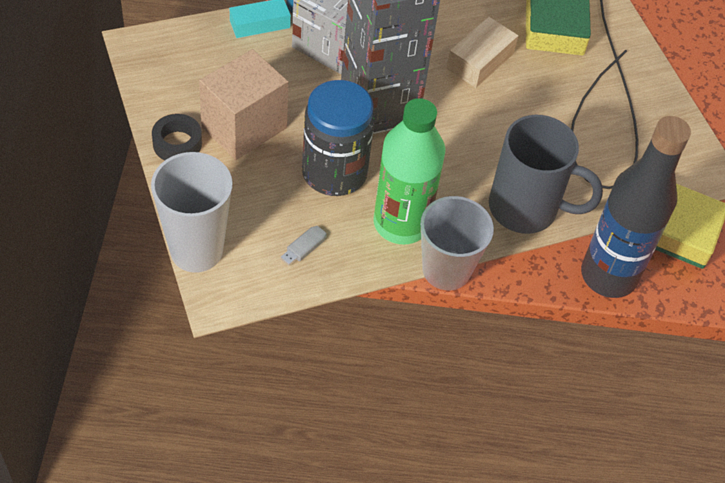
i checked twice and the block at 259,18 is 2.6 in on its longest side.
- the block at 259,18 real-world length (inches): 2.6
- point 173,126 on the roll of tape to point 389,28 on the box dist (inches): 10.2
